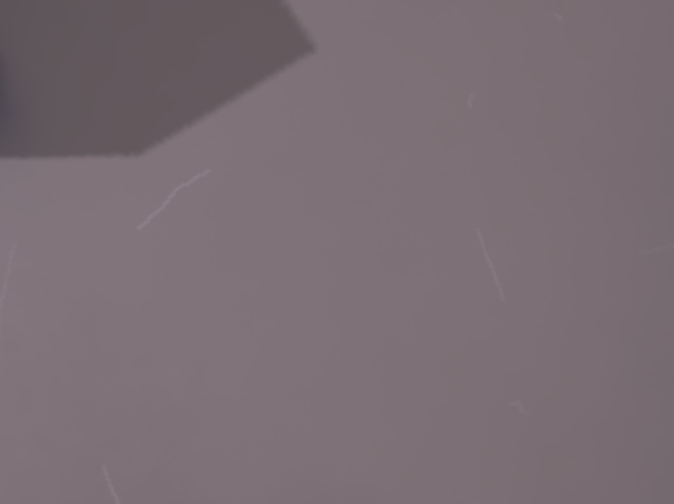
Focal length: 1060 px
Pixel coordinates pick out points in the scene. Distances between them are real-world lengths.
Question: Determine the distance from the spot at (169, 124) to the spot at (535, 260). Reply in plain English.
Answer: The distance from the spot at (169, 124) to the spot at (535, 260) is 84 mm.

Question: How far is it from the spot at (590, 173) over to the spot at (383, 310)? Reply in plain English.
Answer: The distance from the spot at (590, 173) to the spot at (383, 310) is 59 mm.

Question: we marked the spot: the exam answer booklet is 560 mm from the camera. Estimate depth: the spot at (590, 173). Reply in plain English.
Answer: The distance from the camera to the spot at (590, 173) is 242 mm.

